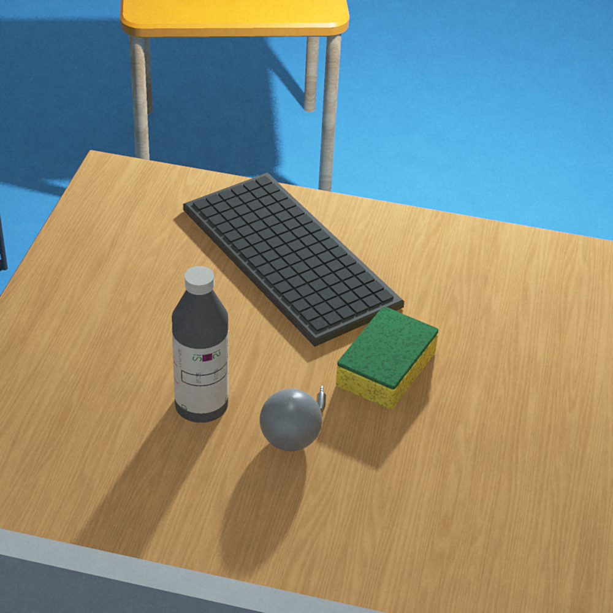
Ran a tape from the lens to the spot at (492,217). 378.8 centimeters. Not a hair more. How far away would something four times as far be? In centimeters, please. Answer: 1515.2 centimeters
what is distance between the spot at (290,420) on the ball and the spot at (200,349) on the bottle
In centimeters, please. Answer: about 15.4 centimeters
